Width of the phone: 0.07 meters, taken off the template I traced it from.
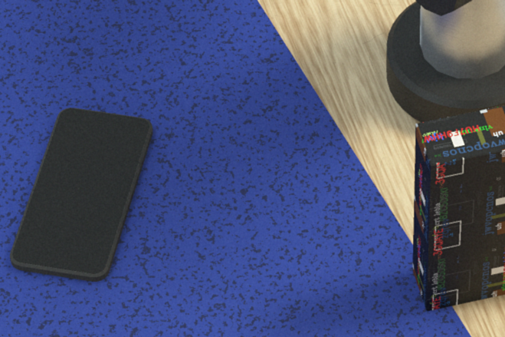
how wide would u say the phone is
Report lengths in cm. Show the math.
Real size ≈ 7.0 cm, as given
There's nothing to calculate: the width is 7.0 cm.
